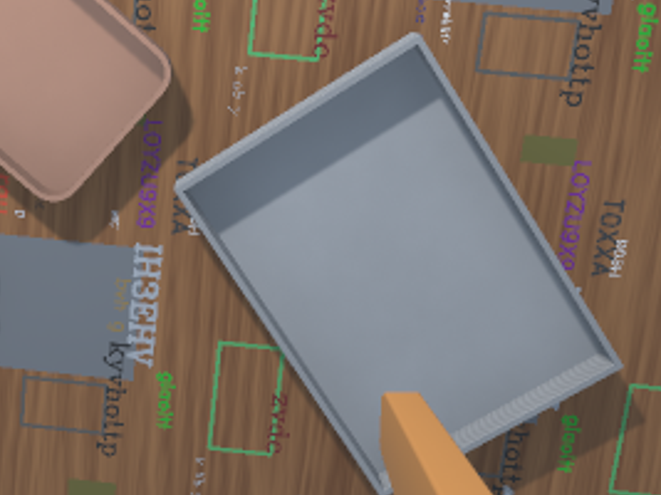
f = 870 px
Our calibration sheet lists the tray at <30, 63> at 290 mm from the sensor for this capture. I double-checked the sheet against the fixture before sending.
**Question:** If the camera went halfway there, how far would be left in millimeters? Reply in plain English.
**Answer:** That comes to 145 mm.

